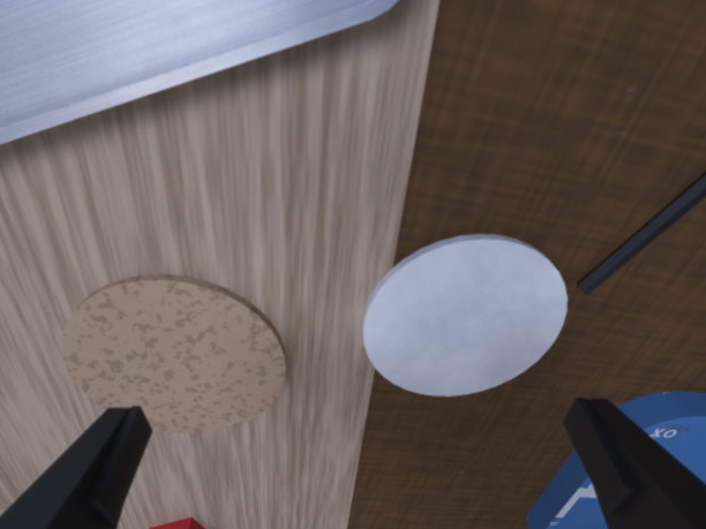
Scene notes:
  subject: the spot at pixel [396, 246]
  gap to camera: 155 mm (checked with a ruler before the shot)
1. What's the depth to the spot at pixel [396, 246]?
155 mm
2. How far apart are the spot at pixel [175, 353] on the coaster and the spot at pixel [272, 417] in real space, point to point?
61 mm
